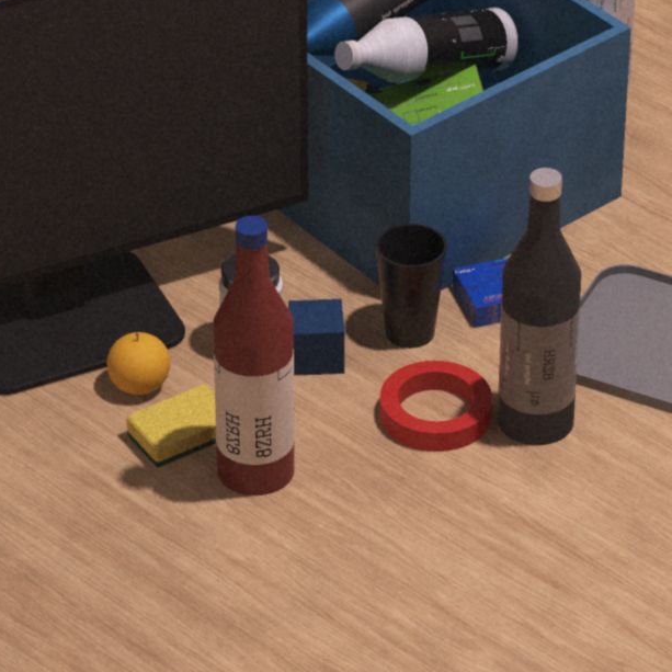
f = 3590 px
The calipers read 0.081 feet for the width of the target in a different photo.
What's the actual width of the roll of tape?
Approx. 0.4 feet
